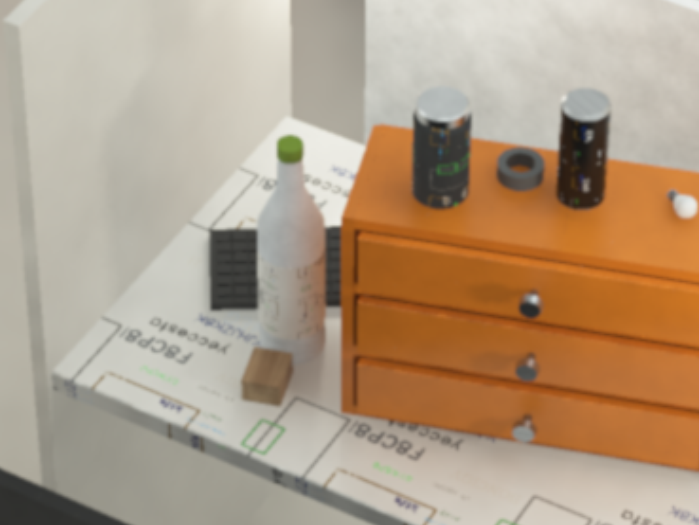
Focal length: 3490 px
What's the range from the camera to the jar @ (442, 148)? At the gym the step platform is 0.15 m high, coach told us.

3.7 m

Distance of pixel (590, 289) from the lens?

3.7 m

